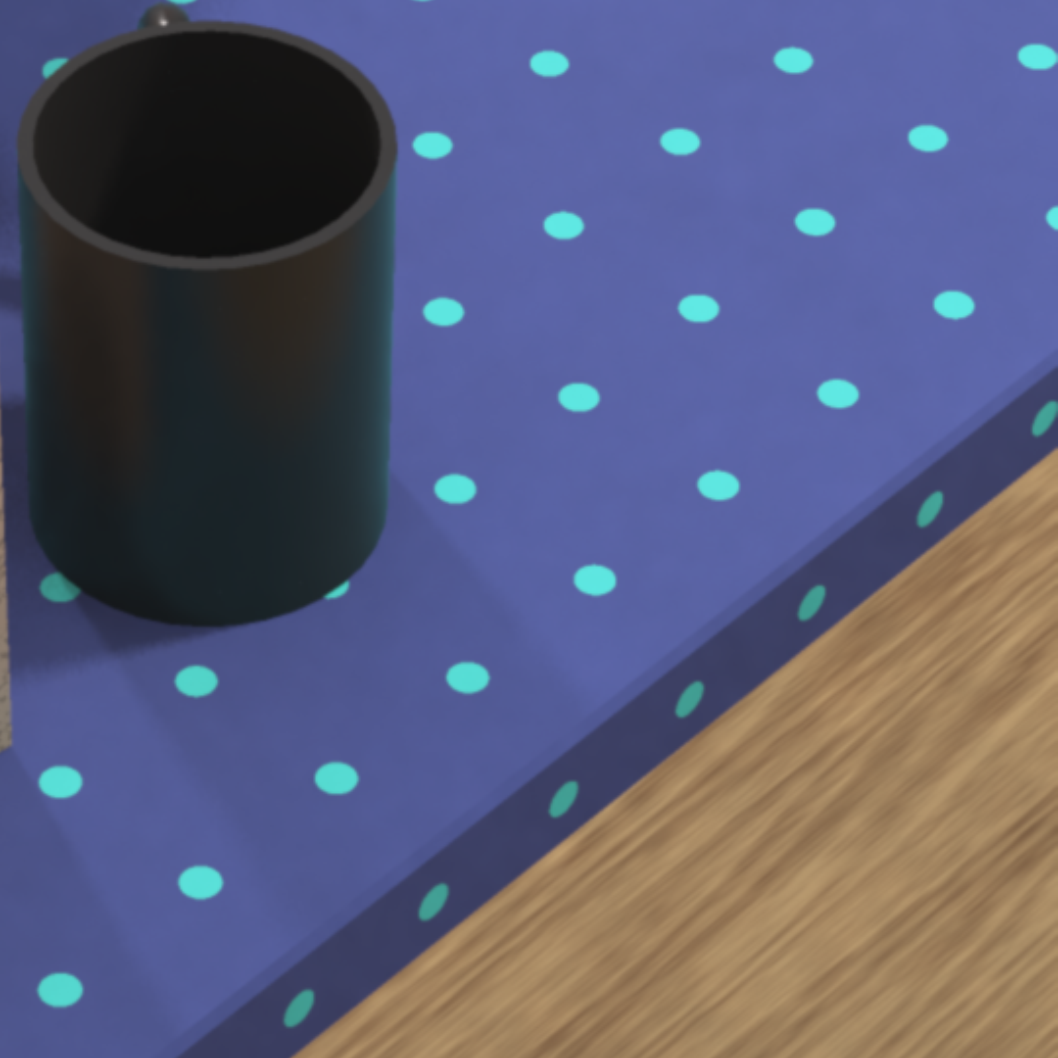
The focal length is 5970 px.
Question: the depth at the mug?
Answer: The mug sits about 43.2 in away.

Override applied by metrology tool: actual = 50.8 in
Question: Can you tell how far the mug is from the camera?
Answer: The camera is 50.8 in from the mug.

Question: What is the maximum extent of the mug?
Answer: 5.3 in end to end.

